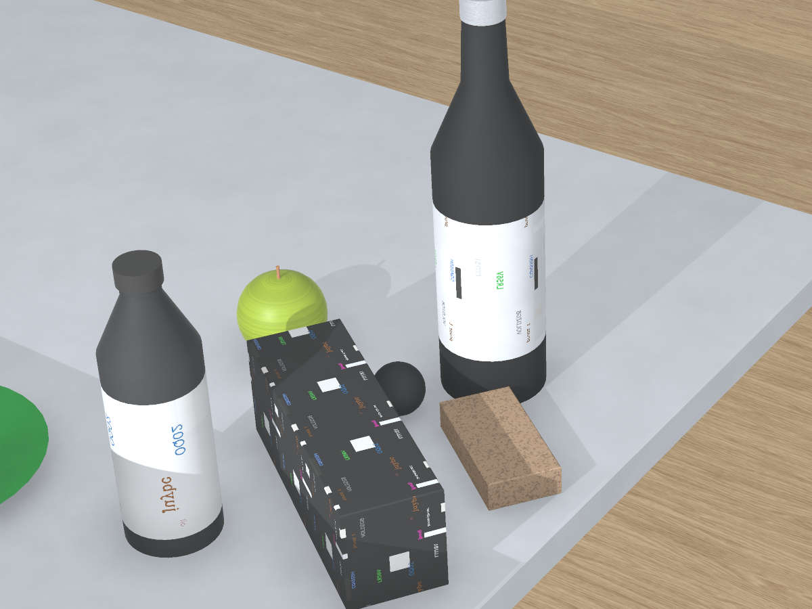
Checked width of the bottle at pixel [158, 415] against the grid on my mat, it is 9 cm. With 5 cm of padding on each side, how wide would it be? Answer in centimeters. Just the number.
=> 19
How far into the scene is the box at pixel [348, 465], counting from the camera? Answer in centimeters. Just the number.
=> 172
